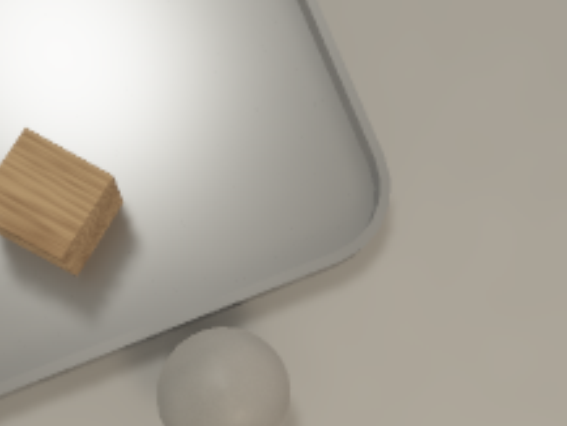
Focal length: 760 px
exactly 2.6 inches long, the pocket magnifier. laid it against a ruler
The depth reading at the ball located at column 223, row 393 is 11.1 inches.
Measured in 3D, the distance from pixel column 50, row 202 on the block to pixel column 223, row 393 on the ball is 4 inches.
